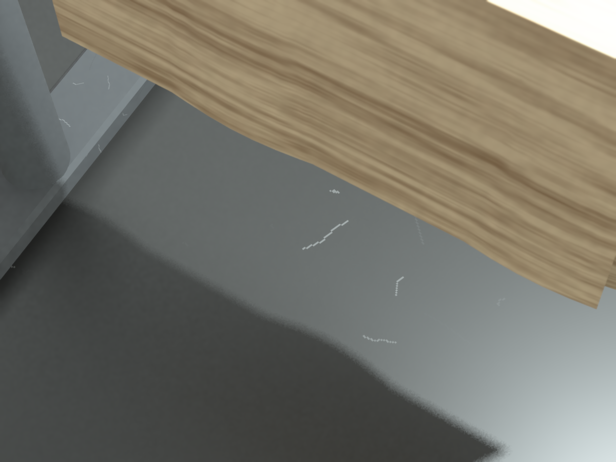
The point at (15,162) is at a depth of 0.51m.
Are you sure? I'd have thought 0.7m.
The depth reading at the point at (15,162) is 0.51m.
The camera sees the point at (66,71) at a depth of 0.55m.
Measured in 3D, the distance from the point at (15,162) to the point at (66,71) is 0.06m.
